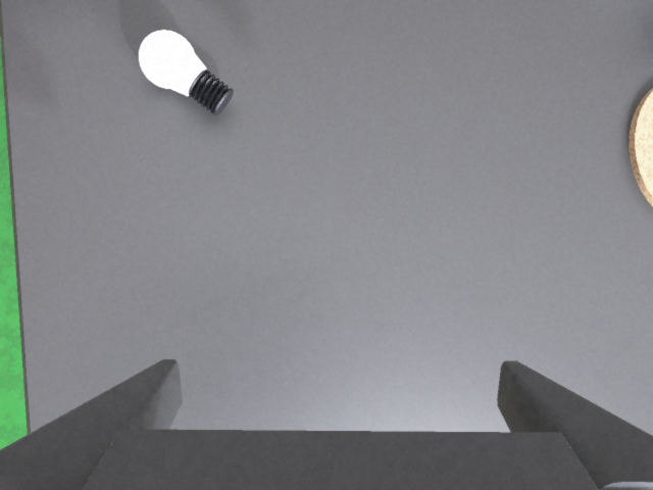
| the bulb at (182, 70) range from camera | 19 cm |
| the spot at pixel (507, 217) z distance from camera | 24 cm |
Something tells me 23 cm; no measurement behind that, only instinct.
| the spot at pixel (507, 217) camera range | 24 cm |
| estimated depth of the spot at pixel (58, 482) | 8 cm |
